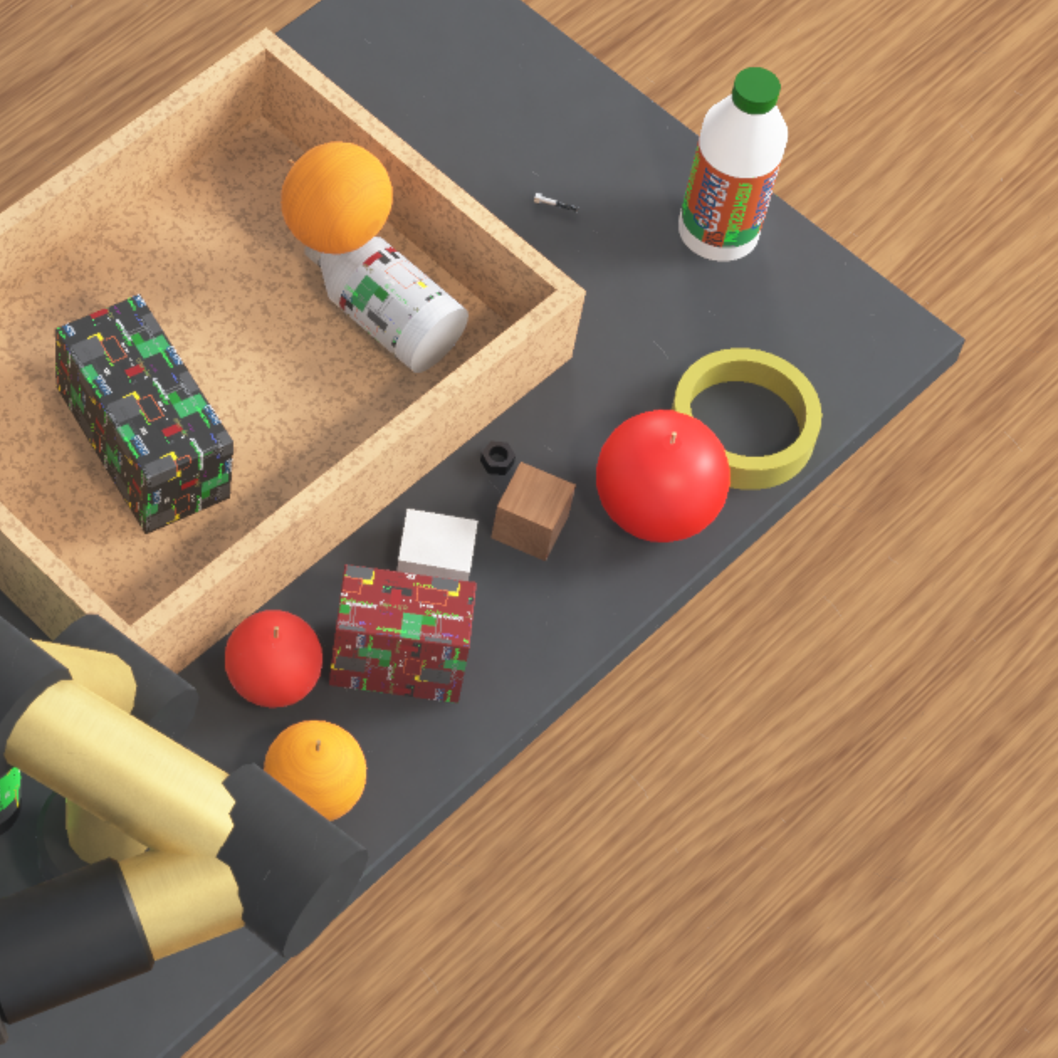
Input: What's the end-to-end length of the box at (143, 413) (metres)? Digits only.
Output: 0.15
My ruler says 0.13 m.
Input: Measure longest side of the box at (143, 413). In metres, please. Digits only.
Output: 0.13
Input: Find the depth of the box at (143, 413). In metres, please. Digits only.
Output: 1.76
